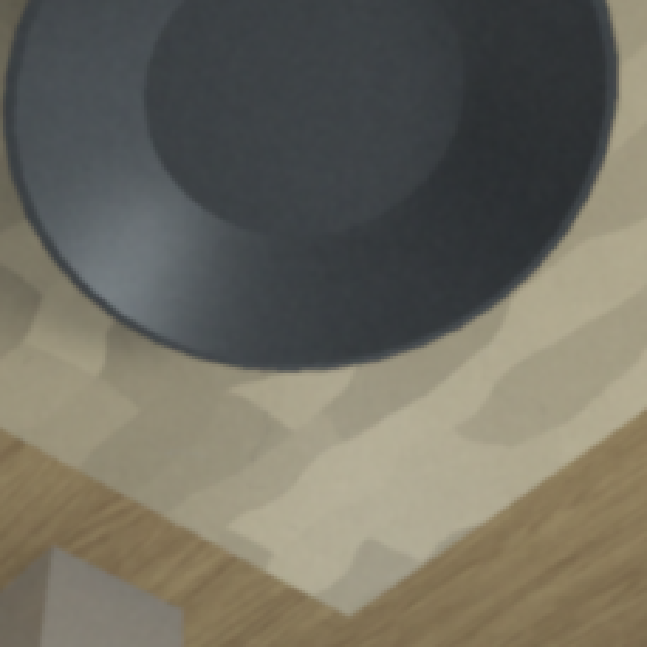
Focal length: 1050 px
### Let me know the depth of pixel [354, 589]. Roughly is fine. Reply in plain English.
0.41 m from the camera.

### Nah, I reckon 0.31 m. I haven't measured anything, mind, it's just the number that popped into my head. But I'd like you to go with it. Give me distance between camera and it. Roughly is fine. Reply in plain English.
The camera is 0.41 m from pixel [354, 589].

